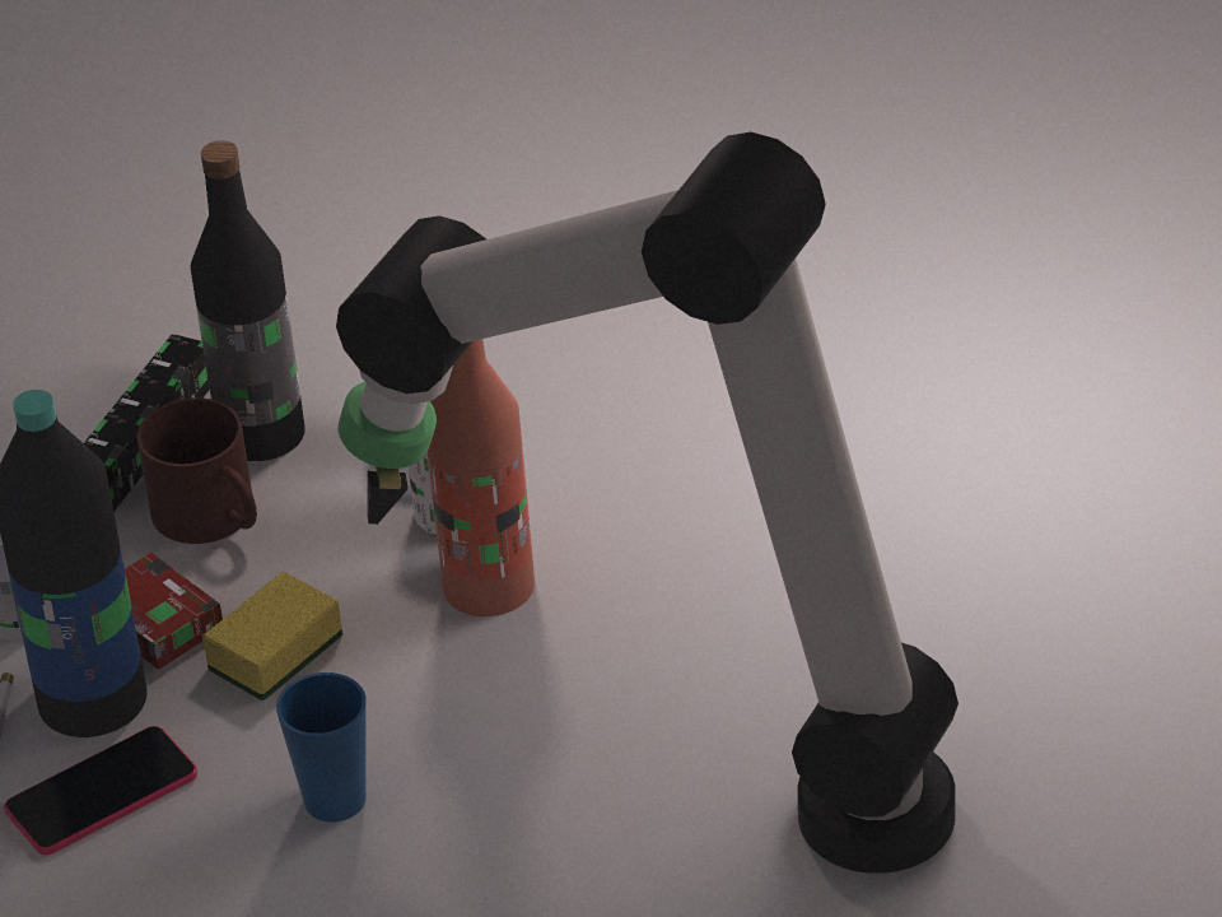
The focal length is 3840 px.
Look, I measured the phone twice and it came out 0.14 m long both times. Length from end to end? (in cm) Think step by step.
Real span ≈ 14.0 cm, as given
So the length is 14.0 cm.
